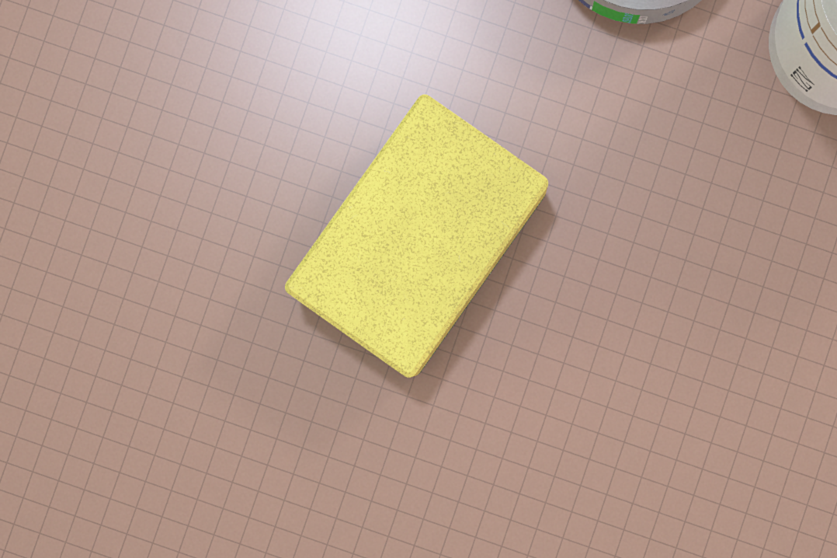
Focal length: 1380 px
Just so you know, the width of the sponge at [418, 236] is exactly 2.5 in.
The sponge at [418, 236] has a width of 2.5 in.
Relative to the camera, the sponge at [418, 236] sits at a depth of 21.5 in.
